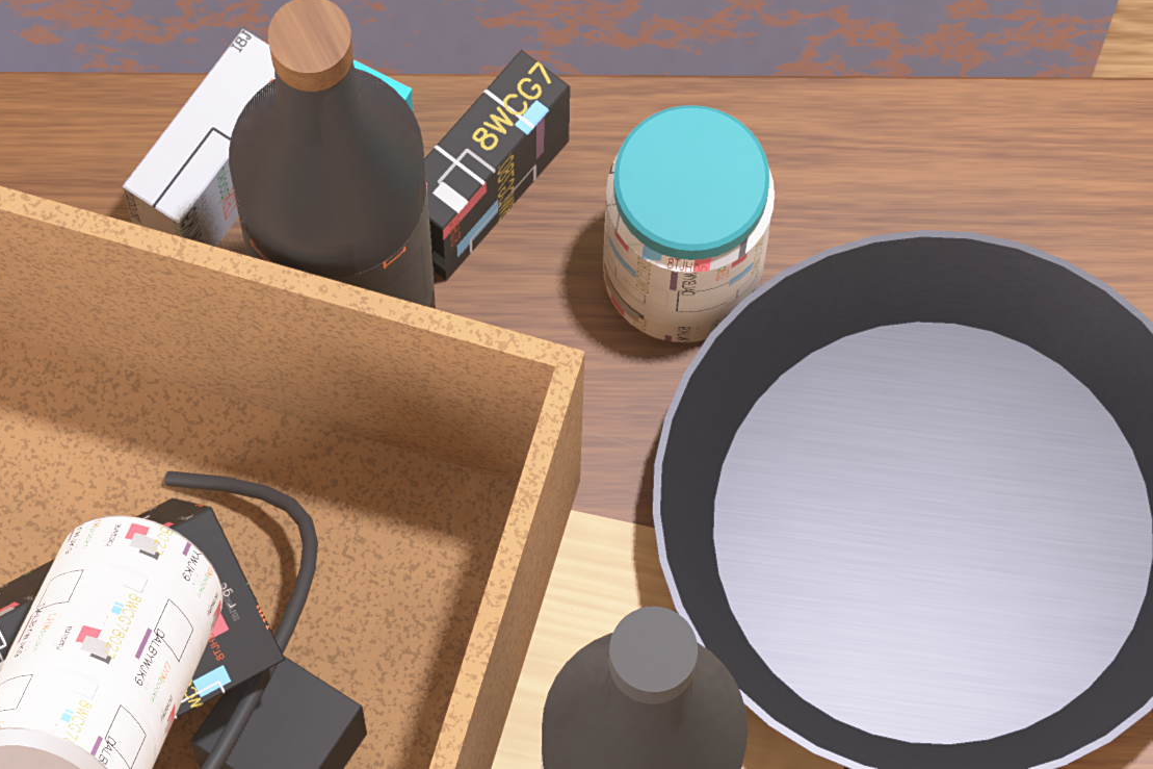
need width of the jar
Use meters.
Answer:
0.07 m
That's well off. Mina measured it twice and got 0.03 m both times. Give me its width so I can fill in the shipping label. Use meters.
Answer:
0.03 m
